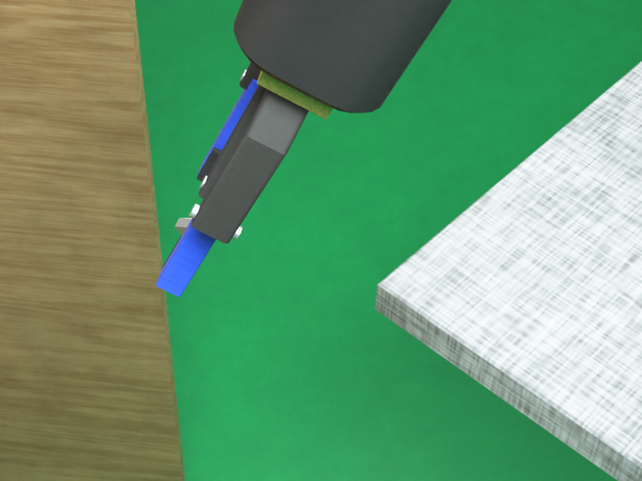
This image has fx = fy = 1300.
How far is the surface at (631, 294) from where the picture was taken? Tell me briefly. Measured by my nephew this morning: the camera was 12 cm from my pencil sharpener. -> The camera is 86.9 cm from the surface at (631, 294).
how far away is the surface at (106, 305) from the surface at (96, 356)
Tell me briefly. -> Straight line: 7.8 cm.
